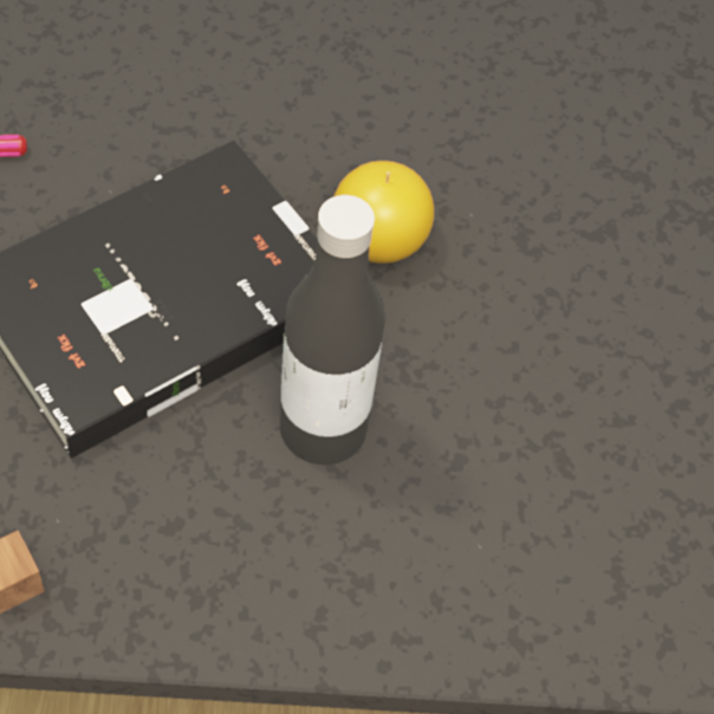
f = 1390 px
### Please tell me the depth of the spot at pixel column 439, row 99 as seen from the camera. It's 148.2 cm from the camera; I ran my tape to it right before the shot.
You said it's 148.2 cm.

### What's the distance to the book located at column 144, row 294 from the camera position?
Depth: 127.3 cm.

